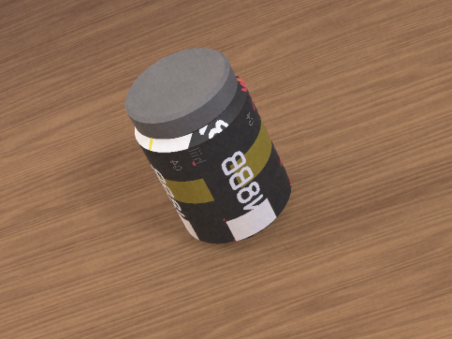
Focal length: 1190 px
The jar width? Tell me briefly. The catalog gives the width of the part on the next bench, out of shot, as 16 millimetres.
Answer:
The true width of the jar is 63 millimetres.
